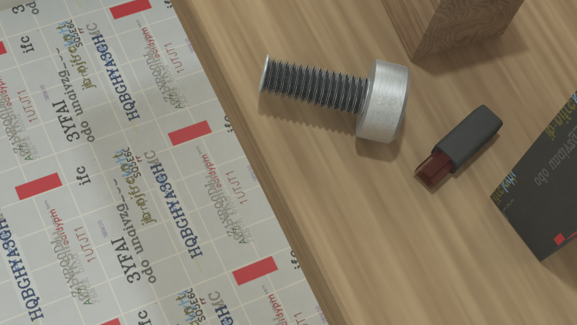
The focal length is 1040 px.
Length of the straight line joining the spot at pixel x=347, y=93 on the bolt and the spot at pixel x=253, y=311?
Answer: 0.868 m.
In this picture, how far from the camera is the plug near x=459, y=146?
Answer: 0.503 m.
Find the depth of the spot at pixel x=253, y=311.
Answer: 1.327 m.
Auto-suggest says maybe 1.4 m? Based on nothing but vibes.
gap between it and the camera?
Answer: 1.327 m.
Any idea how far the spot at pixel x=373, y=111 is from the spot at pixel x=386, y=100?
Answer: 0.008 m.
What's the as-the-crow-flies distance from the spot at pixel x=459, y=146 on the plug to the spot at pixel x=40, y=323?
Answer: 0.891 m.
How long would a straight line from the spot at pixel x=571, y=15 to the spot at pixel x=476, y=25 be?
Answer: 0.069 m.
